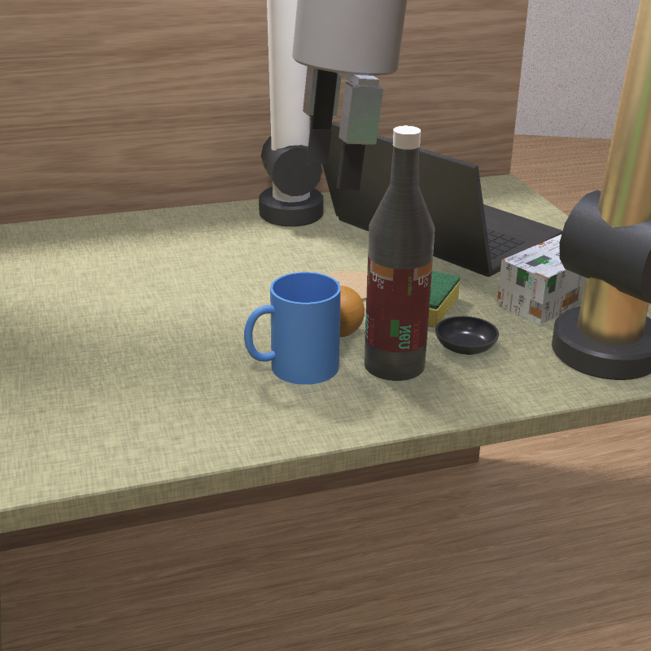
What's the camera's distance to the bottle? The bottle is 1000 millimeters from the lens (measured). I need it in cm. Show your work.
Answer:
Distance from the camera = 100.0 cm (given)
No estimate is needed, so the answer is 100.0 cm.
